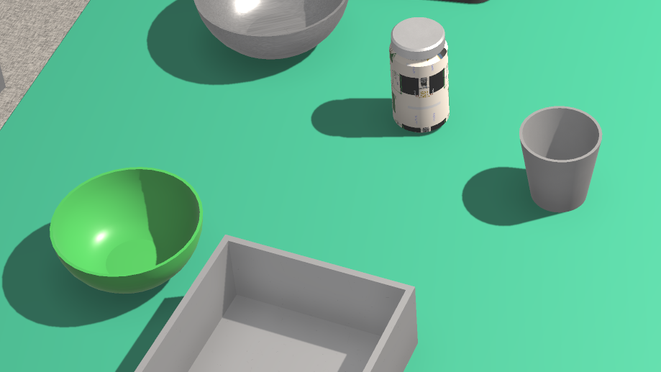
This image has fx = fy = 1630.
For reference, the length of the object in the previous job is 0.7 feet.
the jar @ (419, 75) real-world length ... 0.4 feet
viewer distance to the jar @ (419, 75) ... 5.4 feet
